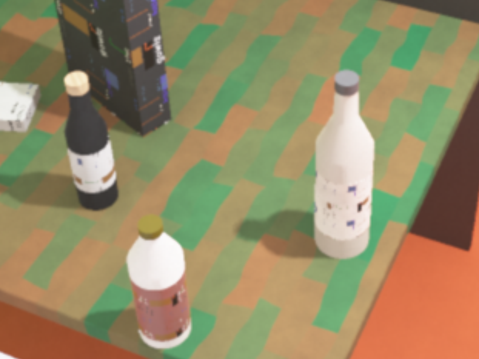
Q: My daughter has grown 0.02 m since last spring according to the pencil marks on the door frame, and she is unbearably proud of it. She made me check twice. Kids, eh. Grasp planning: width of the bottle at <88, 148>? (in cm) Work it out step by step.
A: Distance from the camera ~ 146.9 cm
Edges: (66, 145), (109, 137)
Apparent span = sqrt((109 - 66)**2 + (145 - 137)**2) = 44 px
Focal length ~ 1050 px
Actual span = distance from the camera * apparent span / focal length = 146.9 * 44 / 1050 = 6.2 cm
